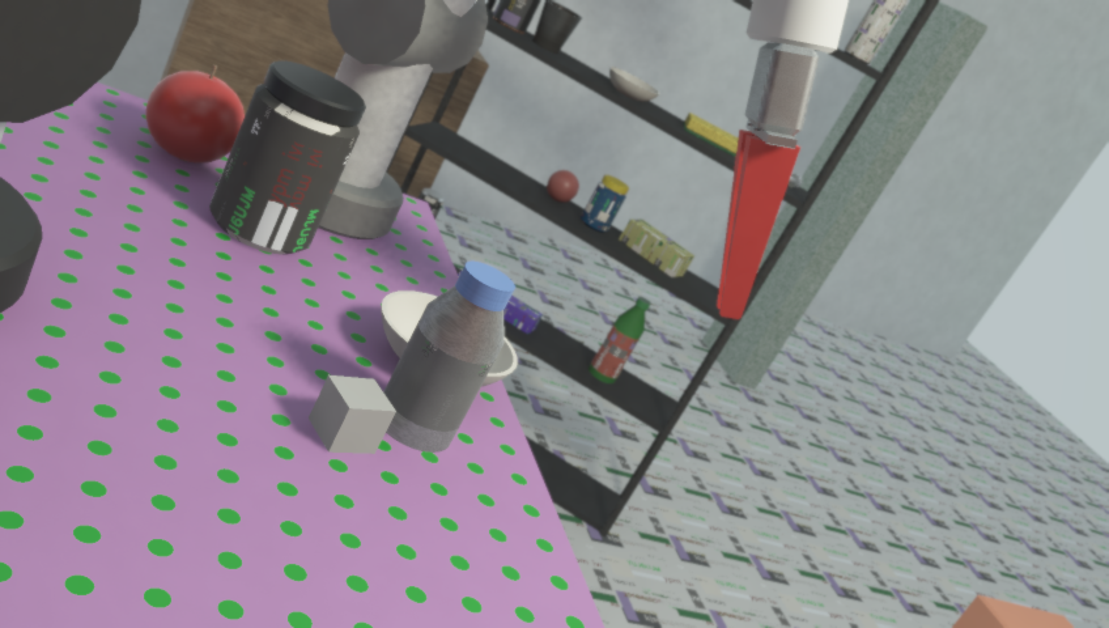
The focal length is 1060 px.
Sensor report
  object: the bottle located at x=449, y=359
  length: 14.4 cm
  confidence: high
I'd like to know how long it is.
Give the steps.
Physical size ≈ 14.4 cm (given)
There's nothing to calculate: the length is 14.4 cm.
